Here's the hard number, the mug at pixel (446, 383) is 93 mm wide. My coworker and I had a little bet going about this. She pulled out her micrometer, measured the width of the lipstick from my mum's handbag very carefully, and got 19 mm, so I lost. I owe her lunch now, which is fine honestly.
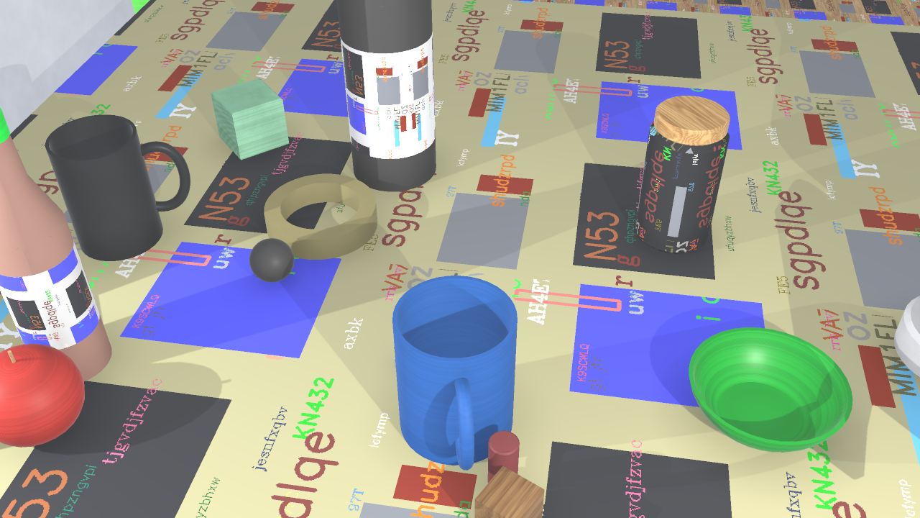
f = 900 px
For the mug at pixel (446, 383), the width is 93 mm.
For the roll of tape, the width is 118 mm.
